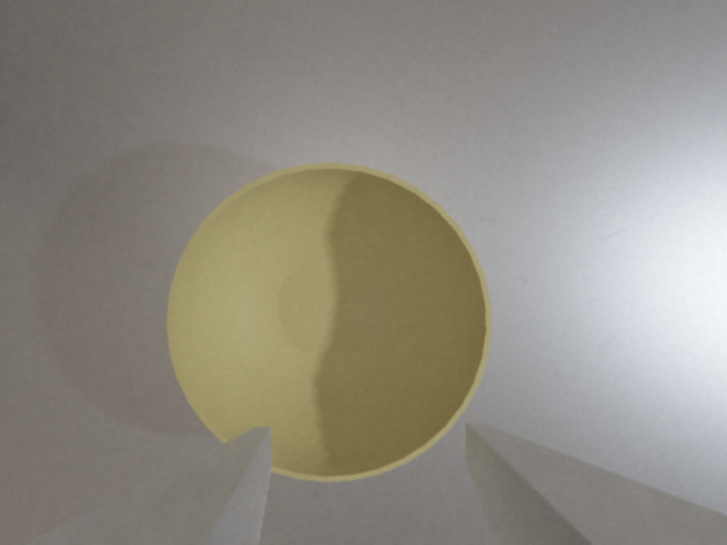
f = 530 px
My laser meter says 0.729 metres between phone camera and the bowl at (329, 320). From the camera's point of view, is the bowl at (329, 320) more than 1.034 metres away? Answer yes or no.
No.
